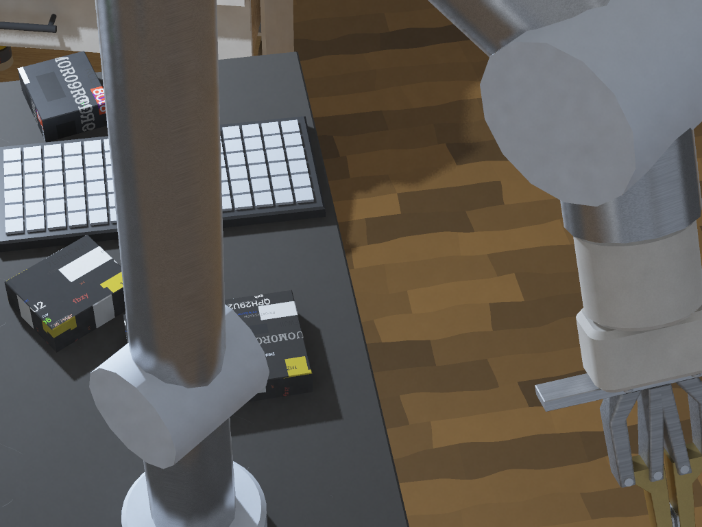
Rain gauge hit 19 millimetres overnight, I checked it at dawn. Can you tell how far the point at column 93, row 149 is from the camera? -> 1547 millimetres.
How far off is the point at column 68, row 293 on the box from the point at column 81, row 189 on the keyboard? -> 142 millimetres.
